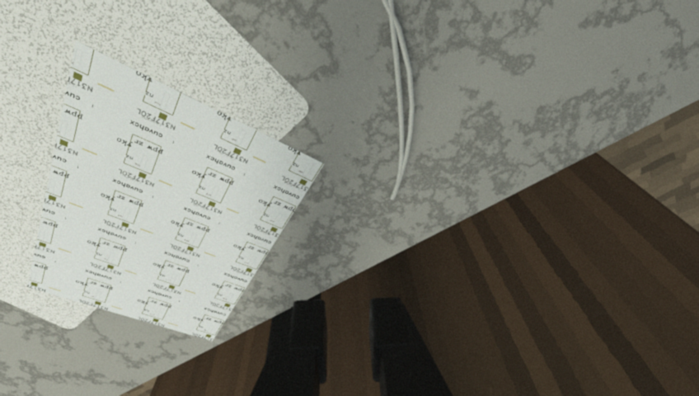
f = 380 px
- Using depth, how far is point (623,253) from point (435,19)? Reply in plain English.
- The Euclidean distance from point (623,253) to point (435,19) measures 55.9 cm.
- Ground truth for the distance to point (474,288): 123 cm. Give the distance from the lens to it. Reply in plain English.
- The distance from the camera to point (474,288) is 123 cm.
